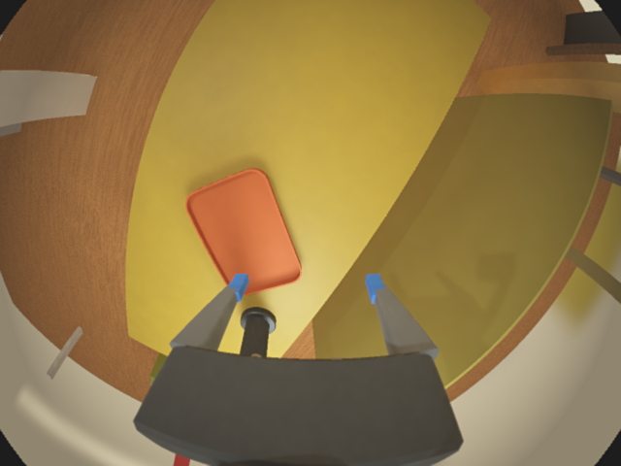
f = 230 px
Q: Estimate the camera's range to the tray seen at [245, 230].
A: 0.429 metres
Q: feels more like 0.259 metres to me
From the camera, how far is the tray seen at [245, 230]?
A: 0.429 metres
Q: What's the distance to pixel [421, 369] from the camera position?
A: 0.071 metres
